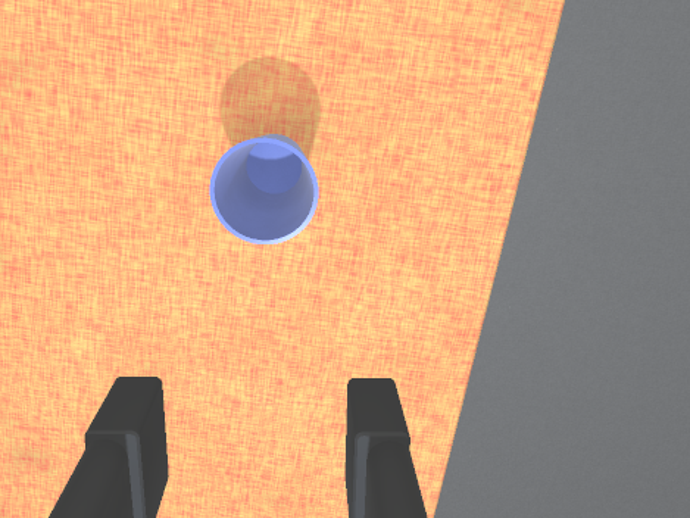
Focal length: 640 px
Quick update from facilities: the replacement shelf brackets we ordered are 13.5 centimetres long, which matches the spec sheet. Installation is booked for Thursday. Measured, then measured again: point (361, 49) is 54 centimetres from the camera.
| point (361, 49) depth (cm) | 54 |
